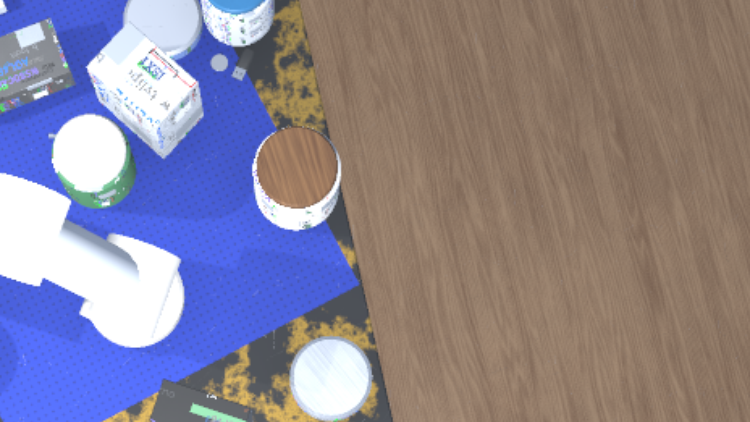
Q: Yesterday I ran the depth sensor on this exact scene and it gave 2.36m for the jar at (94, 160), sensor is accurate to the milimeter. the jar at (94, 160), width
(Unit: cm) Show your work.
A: Distance from the camera ≈ 236.0 cm (as stated)
Edges: (59, 178), (129, 143)
Span in the image = sqrt((129 - 59)^2 + (178 - 143)^2) = 78 px
Focal length ≈ 2460 px
Actual span = distance from the camera * span in the image / focal length = 236.0 * 78 / 2460 = 7.5 cm
